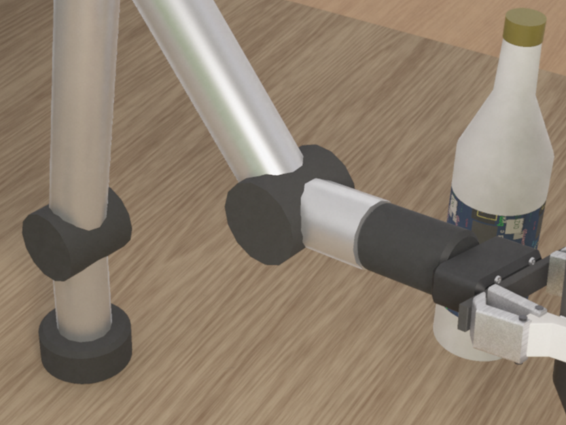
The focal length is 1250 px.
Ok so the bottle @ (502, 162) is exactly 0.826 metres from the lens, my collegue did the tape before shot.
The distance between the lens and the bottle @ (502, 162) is 0.826 metres.
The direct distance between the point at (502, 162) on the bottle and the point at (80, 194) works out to 0.276 metres.
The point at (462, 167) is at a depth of 0.846 metres.
